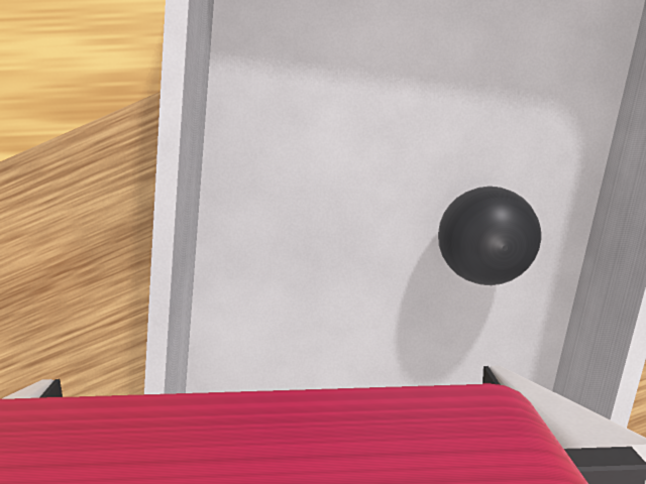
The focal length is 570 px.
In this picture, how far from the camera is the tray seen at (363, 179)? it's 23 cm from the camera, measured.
23 cm
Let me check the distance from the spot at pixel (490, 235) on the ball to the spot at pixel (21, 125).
18.3 cm
